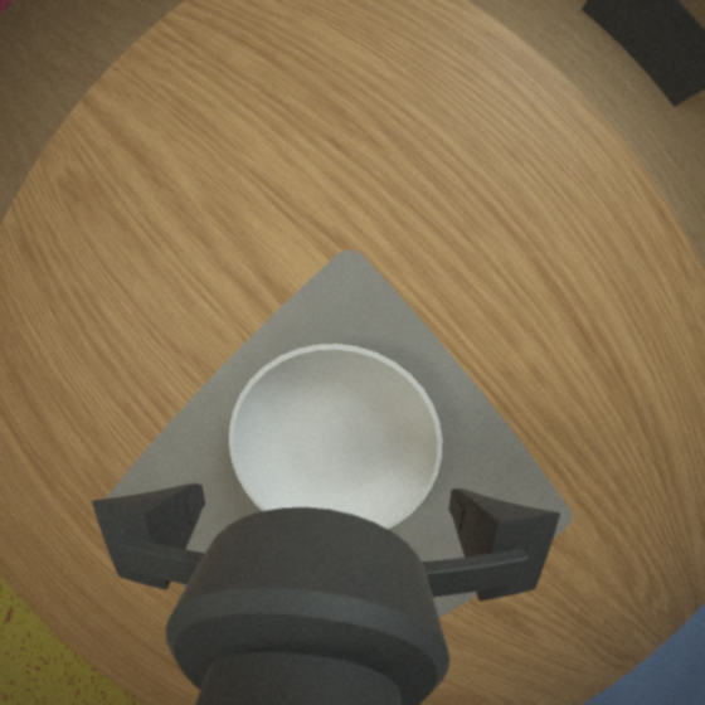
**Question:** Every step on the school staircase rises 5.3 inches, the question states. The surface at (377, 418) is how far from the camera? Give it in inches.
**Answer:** about 8.4 inches

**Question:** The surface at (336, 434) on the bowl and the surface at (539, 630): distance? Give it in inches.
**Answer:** about 12.6 inches

